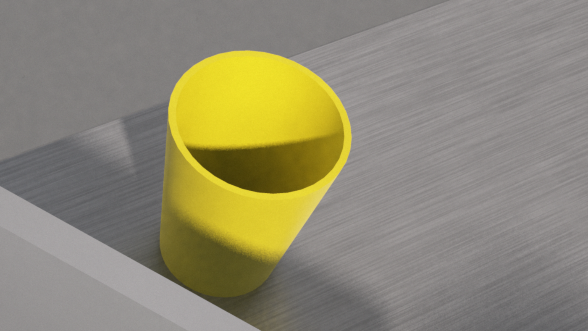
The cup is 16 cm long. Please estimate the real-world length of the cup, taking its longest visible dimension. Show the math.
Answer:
Actual size ≈ 16.0 cm (your figure)
So the length is 16.0 cm.
